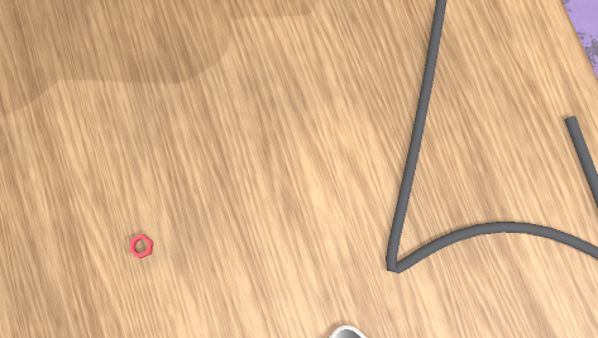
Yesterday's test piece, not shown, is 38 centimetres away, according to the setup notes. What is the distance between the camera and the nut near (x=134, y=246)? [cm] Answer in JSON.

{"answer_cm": 39.2}

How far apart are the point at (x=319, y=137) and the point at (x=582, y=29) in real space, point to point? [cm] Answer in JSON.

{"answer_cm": 116.6}

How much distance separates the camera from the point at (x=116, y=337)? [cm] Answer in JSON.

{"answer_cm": 38.6}

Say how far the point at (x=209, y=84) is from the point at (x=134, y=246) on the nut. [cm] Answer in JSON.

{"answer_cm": 11.3}

